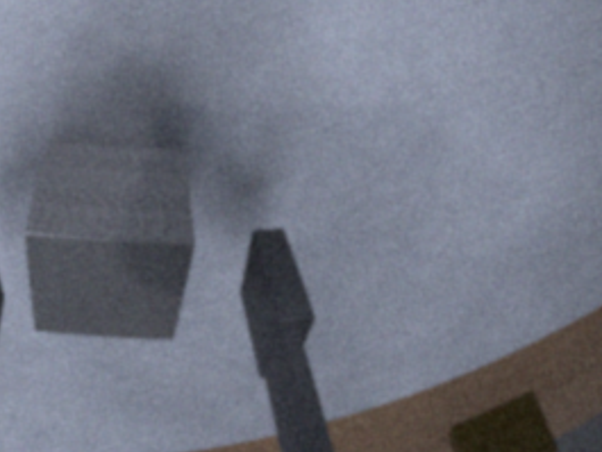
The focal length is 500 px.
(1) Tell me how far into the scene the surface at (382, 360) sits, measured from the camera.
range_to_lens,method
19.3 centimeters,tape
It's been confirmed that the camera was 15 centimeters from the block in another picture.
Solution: 19.3 centimeters
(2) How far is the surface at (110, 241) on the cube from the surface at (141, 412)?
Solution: 12.9 centimeters
